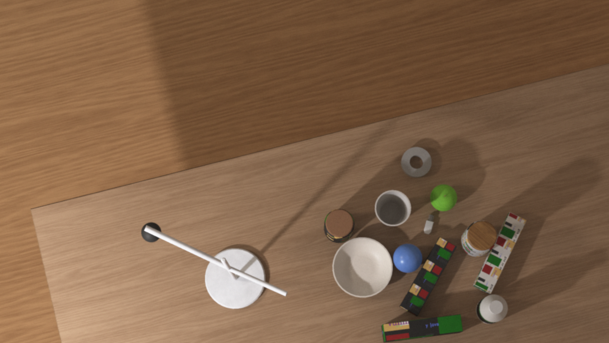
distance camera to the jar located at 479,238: 3.49 m
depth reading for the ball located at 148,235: 3.31 m
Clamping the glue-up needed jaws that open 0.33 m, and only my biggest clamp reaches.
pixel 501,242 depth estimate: 3.59 m
